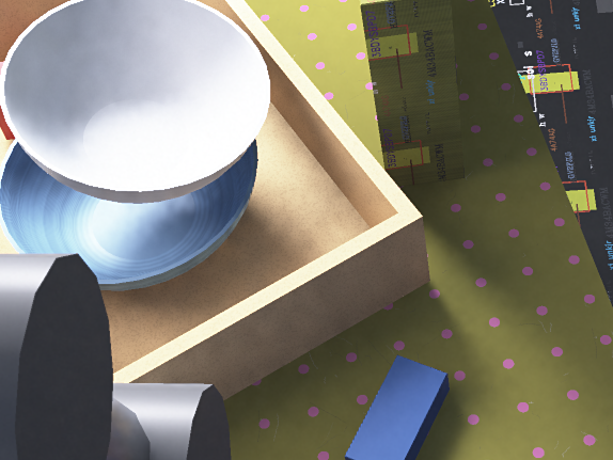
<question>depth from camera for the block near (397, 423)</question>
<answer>around 858 millimeters</answer>
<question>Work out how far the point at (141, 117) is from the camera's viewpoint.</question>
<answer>around 980 millimeters</answer>
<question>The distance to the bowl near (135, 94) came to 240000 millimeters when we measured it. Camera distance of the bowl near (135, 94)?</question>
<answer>That 240000 millimeters doesn't fit this picture. I'd estimate 992 millimeters.</answer>
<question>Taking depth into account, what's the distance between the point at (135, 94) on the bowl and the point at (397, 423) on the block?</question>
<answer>around 310 millimeters</answer>
